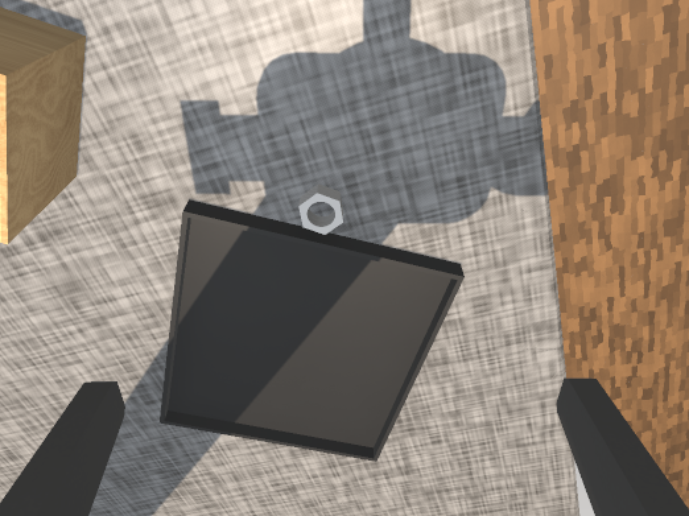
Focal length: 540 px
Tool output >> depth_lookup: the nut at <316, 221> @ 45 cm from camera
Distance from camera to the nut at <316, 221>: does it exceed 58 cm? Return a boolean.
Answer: false
